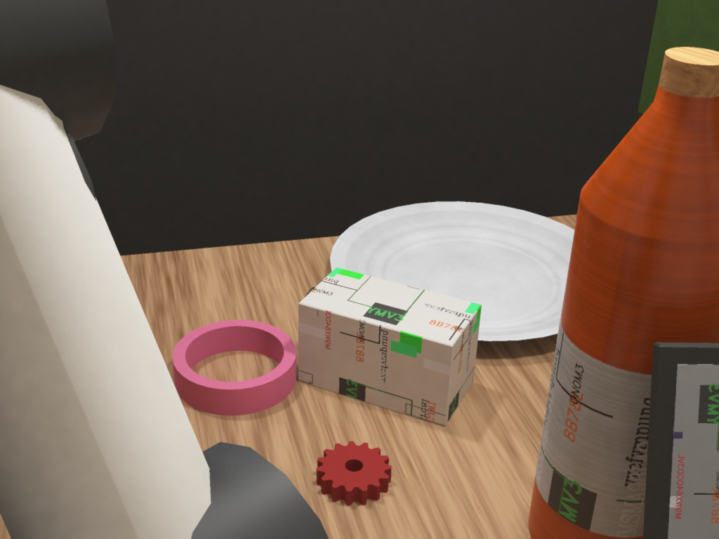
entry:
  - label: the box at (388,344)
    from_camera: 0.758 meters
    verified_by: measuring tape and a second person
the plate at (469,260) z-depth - 1.015 meters.
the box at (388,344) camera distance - 0.758 meters.
